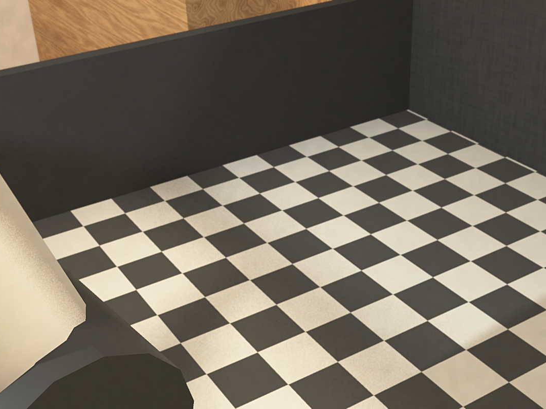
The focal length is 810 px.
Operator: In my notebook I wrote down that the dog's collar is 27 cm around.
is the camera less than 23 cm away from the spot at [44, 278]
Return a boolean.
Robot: False
